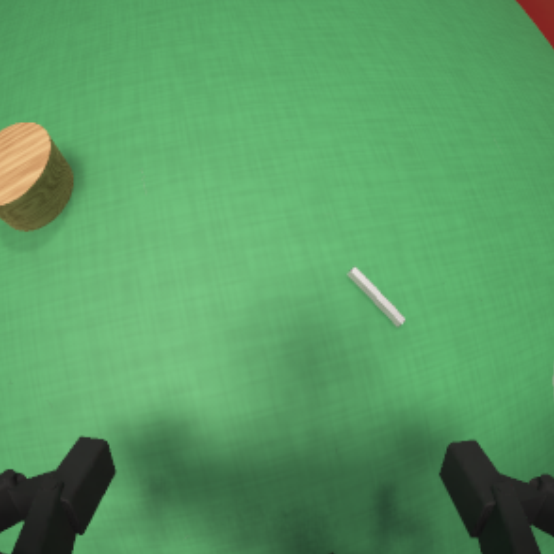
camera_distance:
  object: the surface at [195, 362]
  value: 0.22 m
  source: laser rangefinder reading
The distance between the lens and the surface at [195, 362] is 0.22 m.
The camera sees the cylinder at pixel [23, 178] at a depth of 0.19 m.
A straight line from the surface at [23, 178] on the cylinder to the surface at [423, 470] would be 0.32 m long.
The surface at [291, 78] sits 0.29 m from the camera.
